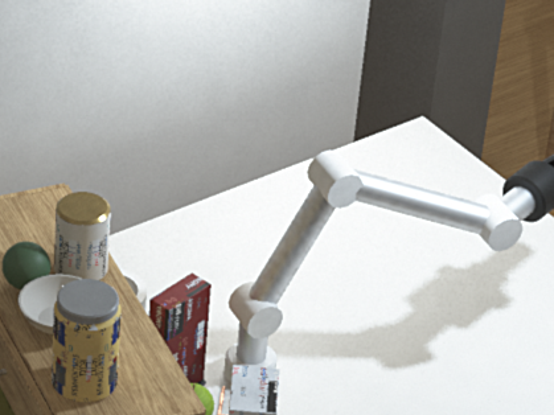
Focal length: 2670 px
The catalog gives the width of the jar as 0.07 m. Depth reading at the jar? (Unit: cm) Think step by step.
Real span ≈ 7.0 cm (as stated)
Edges: (54, 339), (118, 341)
Apparent span = √((118 − 54)² + (341 − 339)²) = 64 px
Distance = focal length × real span ÷ apparent span = 2670 × 7.0 ÷ 64 = 292.0 cm
